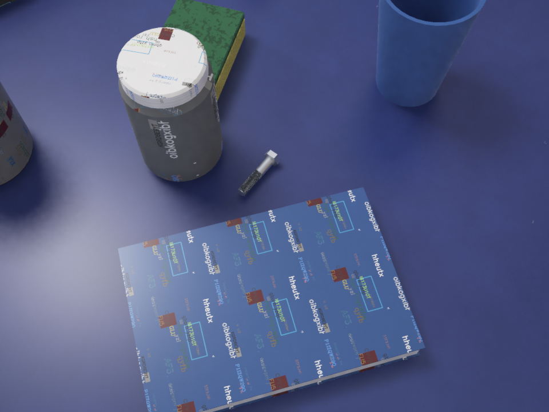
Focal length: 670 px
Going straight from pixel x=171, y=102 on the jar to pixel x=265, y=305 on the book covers 6.2in.
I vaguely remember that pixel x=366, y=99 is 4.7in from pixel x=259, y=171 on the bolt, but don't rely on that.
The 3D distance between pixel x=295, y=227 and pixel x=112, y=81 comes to 8.8in.
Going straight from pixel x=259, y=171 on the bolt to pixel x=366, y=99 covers 4.8in.
